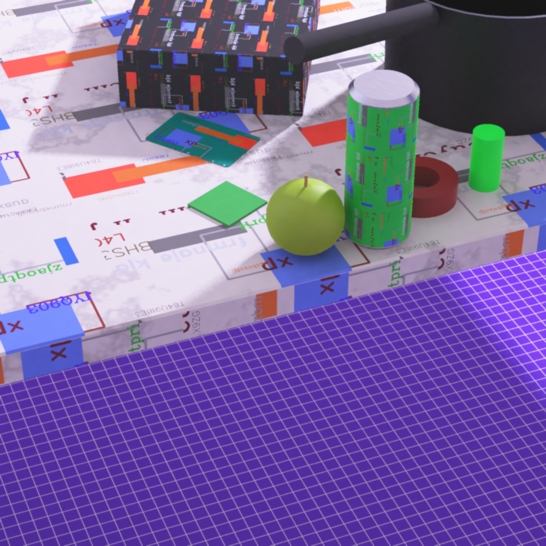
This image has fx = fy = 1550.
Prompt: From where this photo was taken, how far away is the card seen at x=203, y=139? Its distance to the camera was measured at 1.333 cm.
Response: It looks closer to 1.333 m, so I'd double-check that 1.333 cm.

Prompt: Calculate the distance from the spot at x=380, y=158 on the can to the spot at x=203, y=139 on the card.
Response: Roughly 0.232 m

